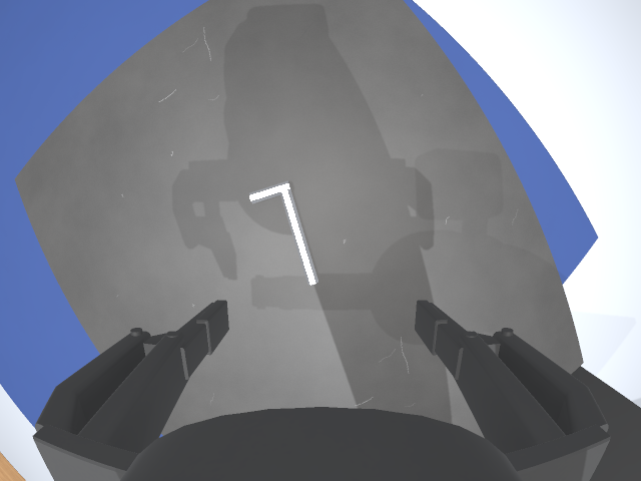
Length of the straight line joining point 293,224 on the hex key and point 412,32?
~13.8 centimeters
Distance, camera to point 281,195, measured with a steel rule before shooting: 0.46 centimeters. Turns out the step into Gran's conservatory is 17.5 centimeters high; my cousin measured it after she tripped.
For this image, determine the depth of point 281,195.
0.46 centimeters can't be right. It looks like about 17.7 centimeters.
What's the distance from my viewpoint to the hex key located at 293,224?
I'd estimate 17.7 centimeters.
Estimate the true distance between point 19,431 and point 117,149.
About 197.2 centimeters apart.
